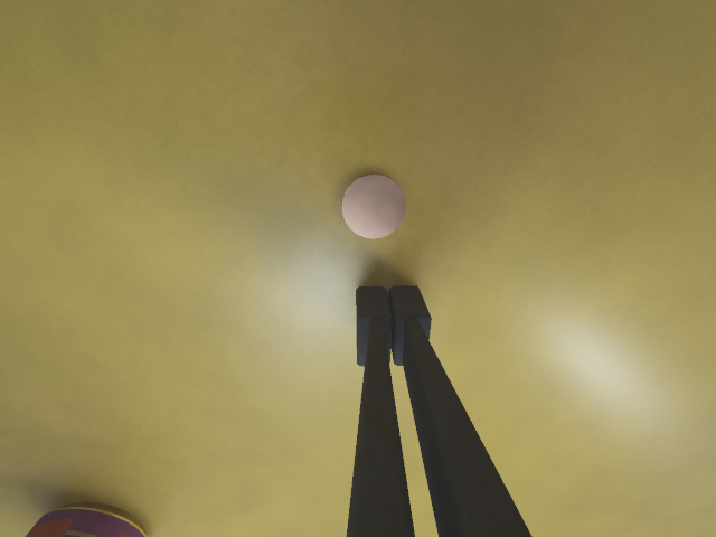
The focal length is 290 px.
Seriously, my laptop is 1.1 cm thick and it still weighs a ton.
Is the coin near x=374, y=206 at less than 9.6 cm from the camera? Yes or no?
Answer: yes
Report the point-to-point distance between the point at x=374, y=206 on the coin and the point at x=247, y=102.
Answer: roughly 4.2 cm
